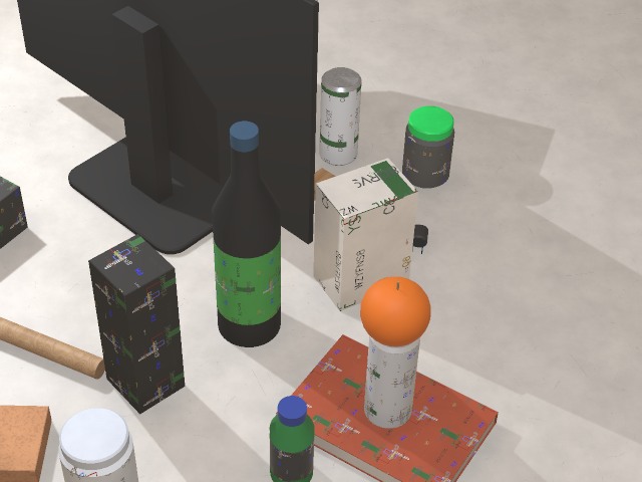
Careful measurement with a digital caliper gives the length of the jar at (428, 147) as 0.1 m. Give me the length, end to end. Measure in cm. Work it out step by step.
Actual span = 10.0 cm (given)
No estimate is needed, so the answer is 10.0 cm.
